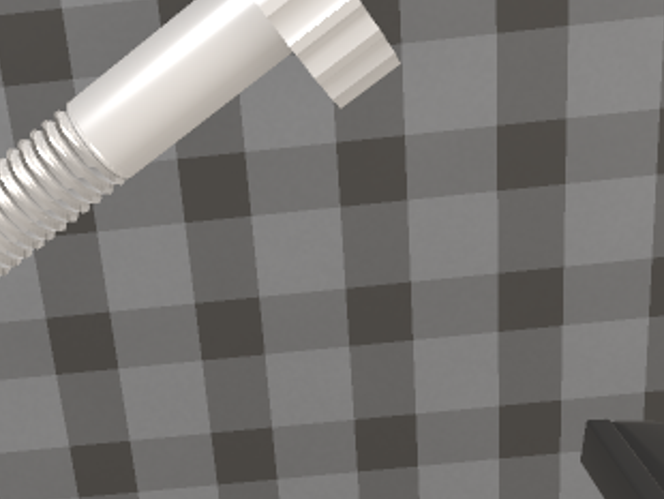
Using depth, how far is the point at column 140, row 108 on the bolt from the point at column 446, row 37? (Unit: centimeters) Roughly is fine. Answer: About 4 centimetres.
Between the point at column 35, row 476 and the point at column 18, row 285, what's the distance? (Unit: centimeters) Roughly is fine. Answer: I'd say 3 centimetres.
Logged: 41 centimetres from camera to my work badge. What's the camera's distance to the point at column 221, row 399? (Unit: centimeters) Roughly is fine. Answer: Somewhere near 12 centimetres.
